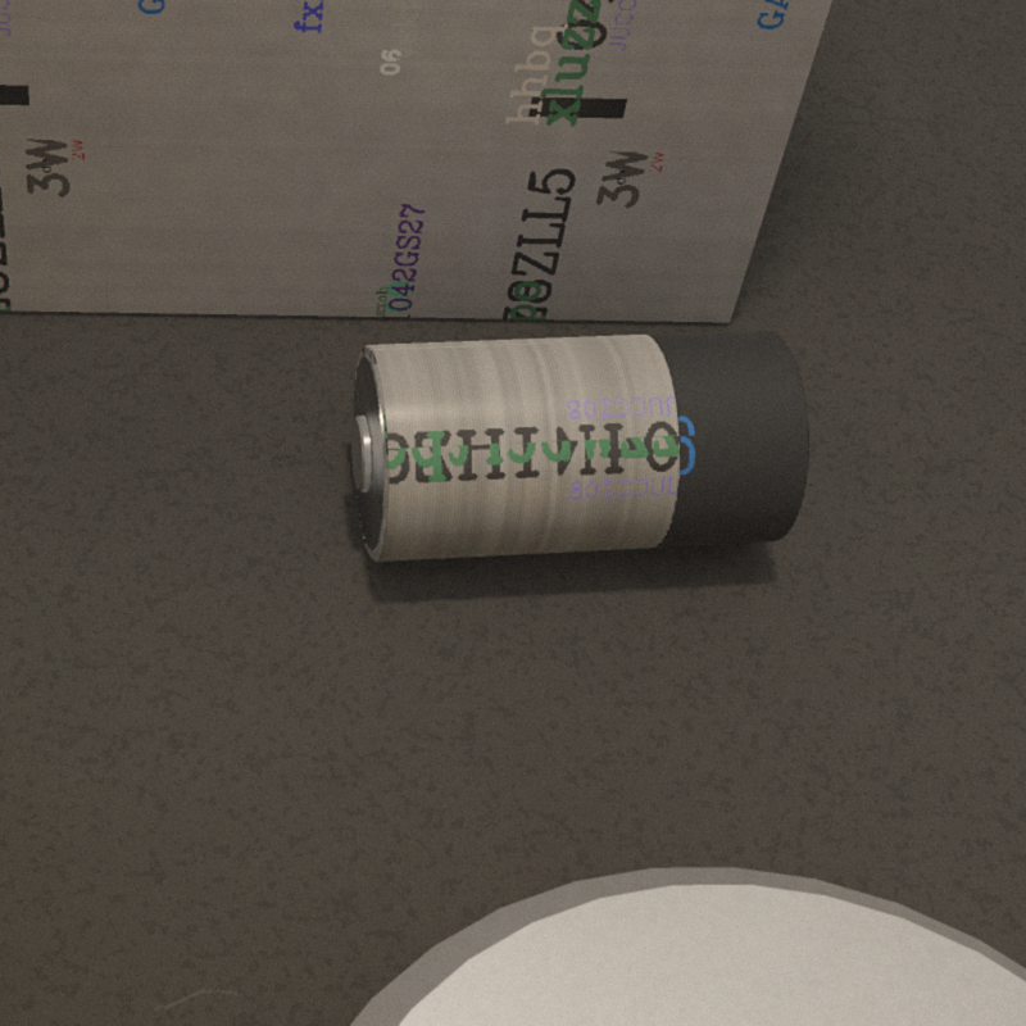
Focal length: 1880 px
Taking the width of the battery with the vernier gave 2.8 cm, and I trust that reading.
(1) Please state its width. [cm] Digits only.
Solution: 2.8
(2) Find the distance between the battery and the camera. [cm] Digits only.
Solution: 23.8
